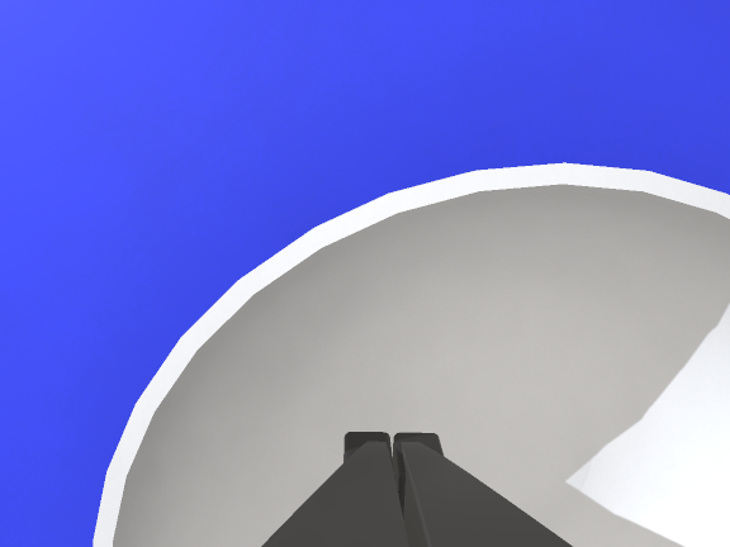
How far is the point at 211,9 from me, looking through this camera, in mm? ~128 mm
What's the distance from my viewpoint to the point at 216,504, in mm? ~136 mm
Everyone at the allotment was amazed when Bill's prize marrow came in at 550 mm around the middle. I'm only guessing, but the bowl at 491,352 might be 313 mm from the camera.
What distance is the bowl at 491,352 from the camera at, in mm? ~146 mm
